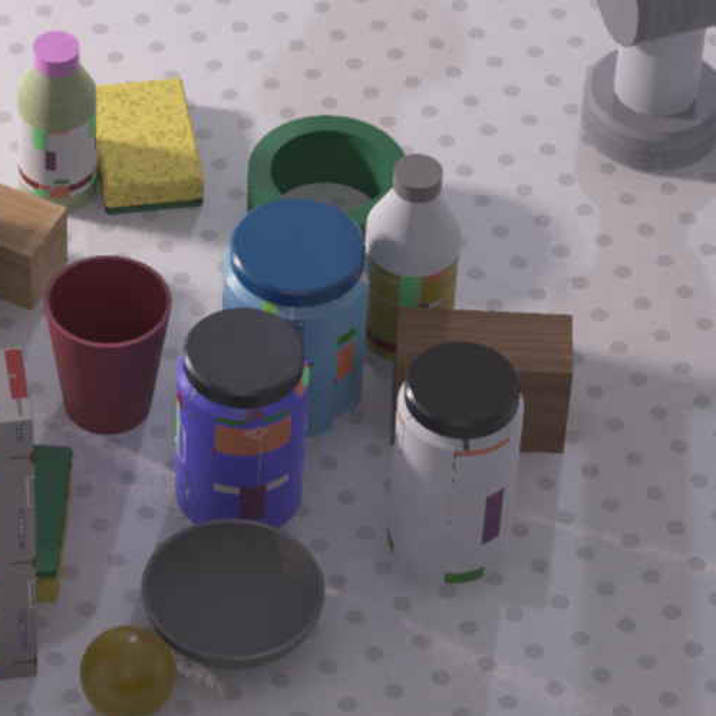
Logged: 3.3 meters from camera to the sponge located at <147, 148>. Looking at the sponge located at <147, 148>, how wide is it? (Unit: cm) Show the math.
Distance = 330.0 cm (your figure)
Endpoints: (96, 150), (195, 141)
Size in the image = sqrt((195 - 96)^2 + (150 - 141)^2) = 99 px
Focal length ≈ 4200 px
True size = distance * size in the image / focal length = 330.0 * 99 / 4200 = 7.8 cm
